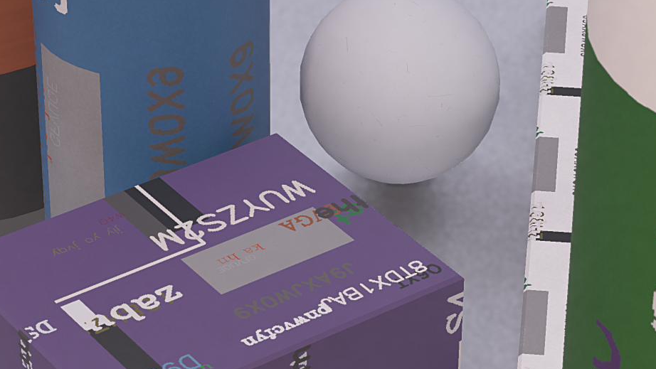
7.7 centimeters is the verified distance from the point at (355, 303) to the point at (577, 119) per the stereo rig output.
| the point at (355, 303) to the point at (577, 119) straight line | 7.7 centimeters |
